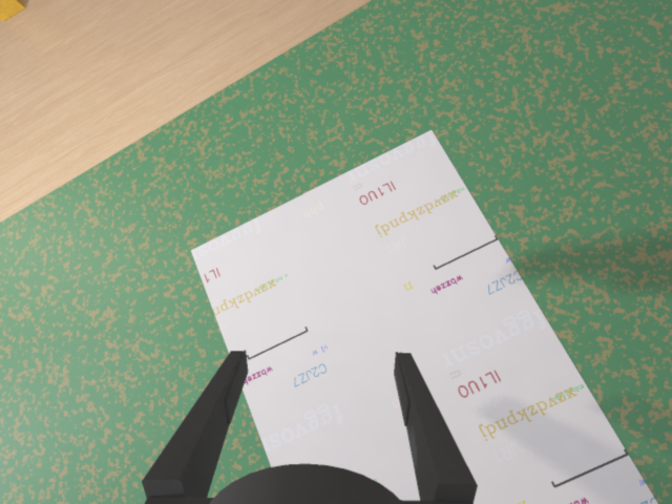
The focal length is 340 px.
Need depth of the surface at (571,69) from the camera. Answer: ~257mm.
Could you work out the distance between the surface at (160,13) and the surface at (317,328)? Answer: ~1830mm.
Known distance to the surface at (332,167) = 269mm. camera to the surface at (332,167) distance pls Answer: 269mm.
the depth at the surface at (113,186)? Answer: ~293mm.
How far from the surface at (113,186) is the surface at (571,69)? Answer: ~377mm.
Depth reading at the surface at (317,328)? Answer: ~247mm.
